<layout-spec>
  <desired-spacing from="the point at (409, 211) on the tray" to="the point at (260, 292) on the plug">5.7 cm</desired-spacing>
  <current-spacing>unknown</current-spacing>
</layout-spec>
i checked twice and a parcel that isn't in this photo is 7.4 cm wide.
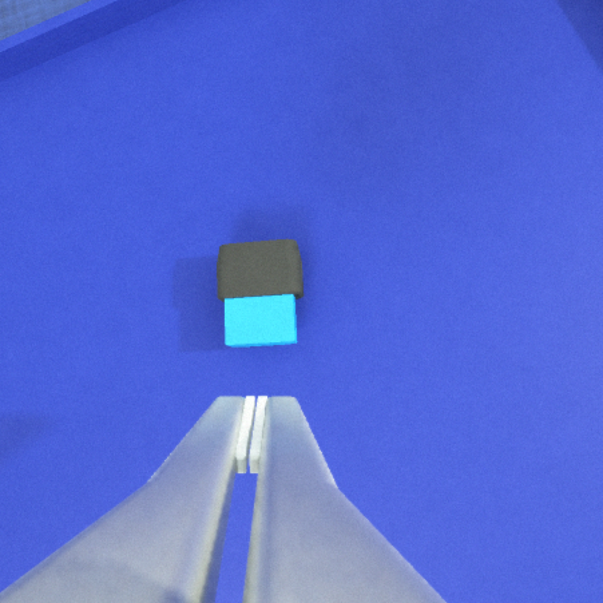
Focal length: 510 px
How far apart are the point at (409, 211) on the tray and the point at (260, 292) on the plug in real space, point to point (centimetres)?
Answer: 6.1 centimetres.
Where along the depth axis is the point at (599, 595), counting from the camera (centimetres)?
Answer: 15.7 centimetres.
